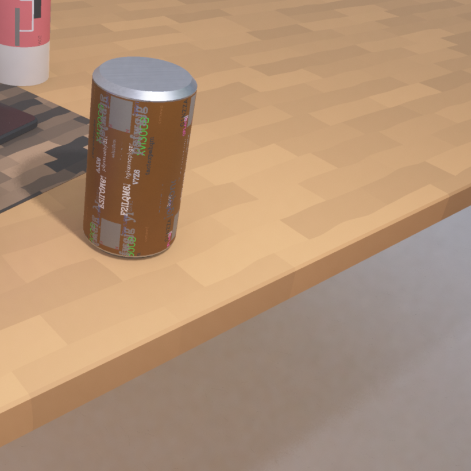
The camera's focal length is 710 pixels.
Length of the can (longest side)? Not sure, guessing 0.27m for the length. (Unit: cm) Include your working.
Distance from the camera ~ 46.8 cm
Edges: (119, 257), (148, 57)
Apparent span = sqrt((148 - 119)**2 + (257 - 57)**2) = 202 px
True span = distance from the camera * apparent span / focal length = 46.8 * 202 / 710 = 13.3 cm
